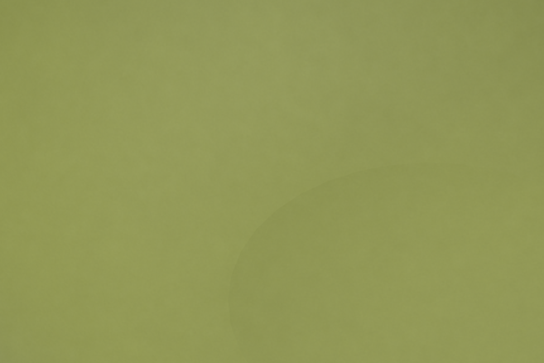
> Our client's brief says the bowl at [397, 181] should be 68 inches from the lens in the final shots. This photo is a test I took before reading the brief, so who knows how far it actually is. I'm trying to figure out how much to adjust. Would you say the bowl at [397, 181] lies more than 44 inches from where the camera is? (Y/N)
N
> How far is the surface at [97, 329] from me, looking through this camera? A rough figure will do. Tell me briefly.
About 11 inches from the camera.
